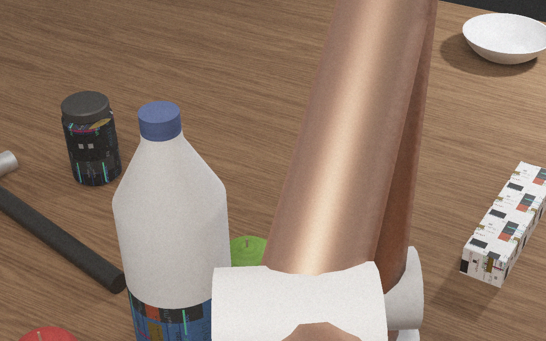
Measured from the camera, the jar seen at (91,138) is 96.6 cm away.
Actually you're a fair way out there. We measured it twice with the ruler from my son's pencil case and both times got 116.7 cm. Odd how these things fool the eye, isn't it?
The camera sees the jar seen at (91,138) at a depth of 116.7 cm.
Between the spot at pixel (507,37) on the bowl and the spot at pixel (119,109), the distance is 77.6 cm.
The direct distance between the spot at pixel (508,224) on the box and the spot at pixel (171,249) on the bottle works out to 53.7 cm.
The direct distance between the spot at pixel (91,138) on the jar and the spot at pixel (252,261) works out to 35 cm.
